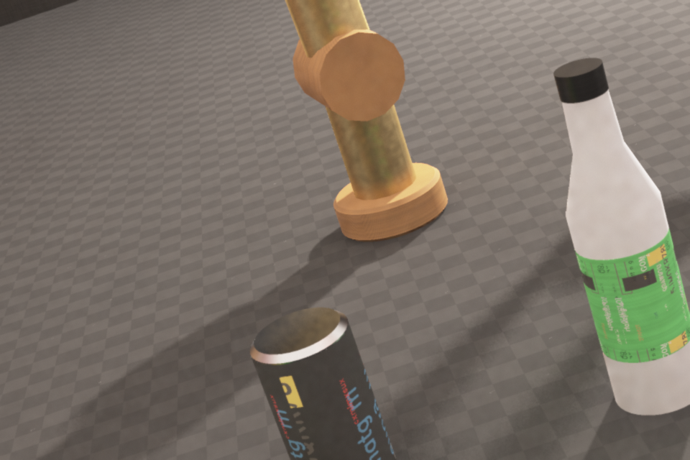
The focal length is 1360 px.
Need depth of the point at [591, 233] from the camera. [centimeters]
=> 83.8 cm
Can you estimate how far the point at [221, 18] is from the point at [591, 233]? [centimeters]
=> 169.6 cm
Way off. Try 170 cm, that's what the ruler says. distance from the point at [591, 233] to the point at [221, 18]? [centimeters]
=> 170 cm
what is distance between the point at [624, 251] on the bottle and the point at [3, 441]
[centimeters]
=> 57.4 cm
